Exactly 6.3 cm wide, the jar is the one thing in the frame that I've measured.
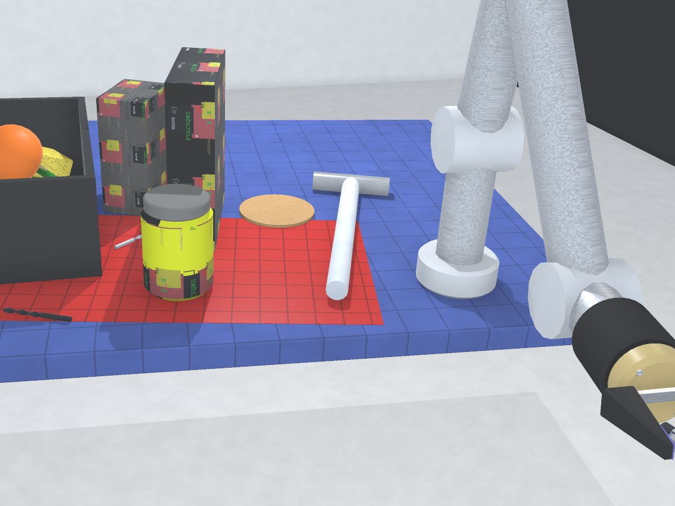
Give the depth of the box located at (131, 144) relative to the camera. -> 89.7 cm.
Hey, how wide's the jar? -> 6.3 cm wide.
